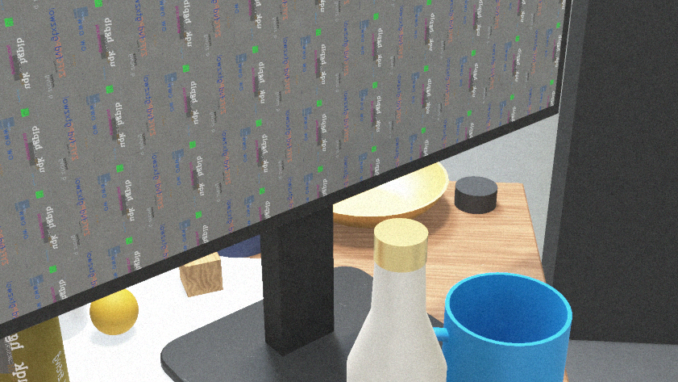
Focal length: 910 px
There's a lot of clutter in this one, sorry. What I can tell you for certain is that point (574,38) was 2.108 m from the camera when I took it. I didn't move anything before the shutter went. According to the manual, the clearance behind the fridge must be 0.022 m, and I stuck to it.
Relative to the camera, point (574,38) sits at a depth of 2.108 m.
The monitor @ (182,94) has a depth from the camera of 0.662 m.
